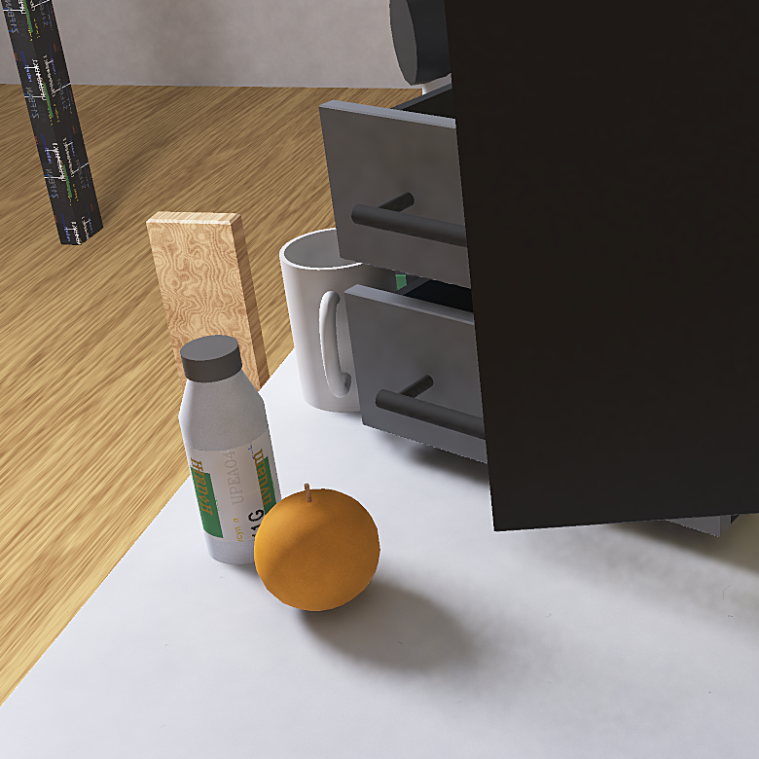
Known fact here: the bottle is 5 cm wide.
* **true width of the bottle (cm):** 5
